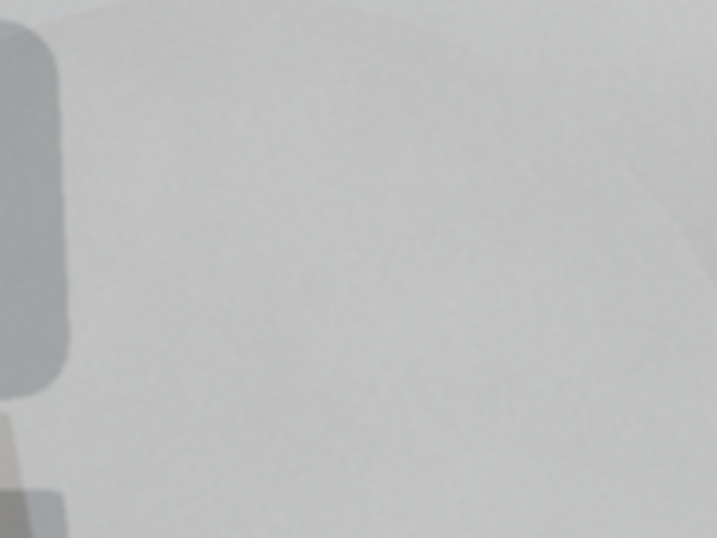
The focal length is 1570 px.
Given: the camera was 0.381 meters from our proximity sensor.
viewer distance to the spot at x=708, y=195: 0.128 meters.
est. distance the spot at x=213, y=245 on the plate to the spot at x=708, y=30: 0.042 meters.
